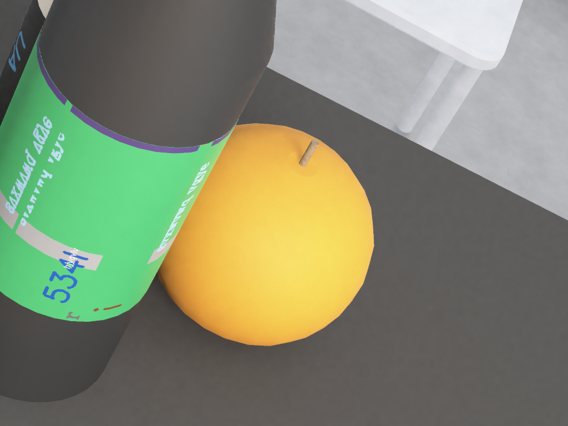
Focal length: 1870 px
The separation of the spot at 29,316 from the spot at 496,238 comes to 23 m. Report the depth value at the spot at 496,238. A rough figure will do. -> approx. 72 cm
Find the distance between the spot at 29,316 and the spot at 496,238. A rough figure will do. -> It looks closer to 23 cm, so I'd double-check that 23 m.
